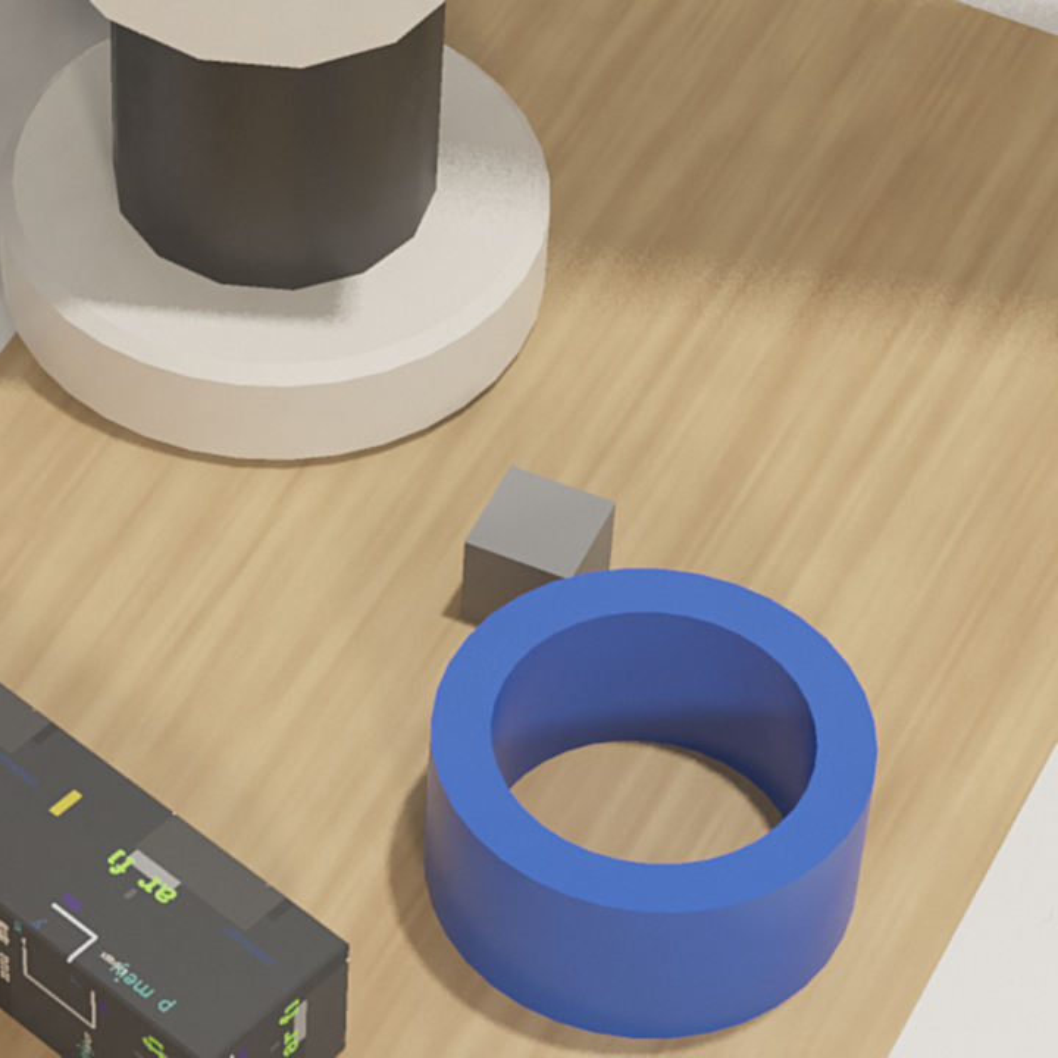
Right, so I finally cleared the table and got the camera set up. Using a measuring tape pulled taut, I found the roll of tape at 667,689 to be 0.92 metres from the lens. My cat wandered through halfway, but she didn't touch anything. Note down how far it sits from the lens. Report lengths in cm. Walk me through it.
Distance from the camera = 92.0 cm (your figure)
Answer: 92.0 cm
